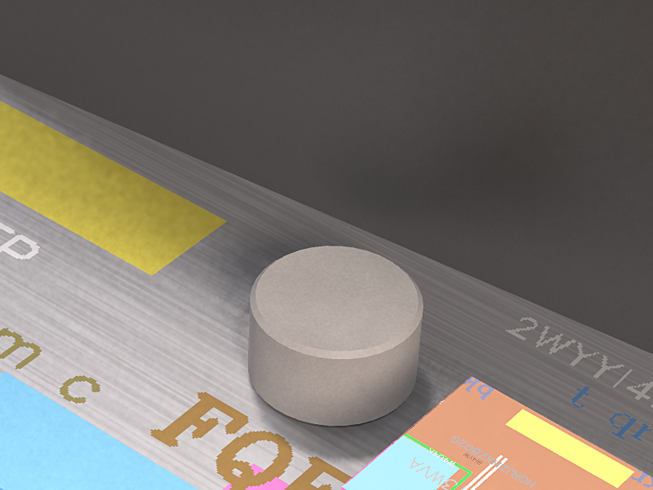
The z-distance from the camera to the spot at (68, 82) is 62.2 centimeters.
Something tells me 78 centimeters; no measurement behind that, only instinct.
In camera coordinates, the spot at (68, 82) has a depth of 62.2 centimeters.
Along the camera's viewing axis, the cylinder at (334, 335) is 51.6 centimeters out.
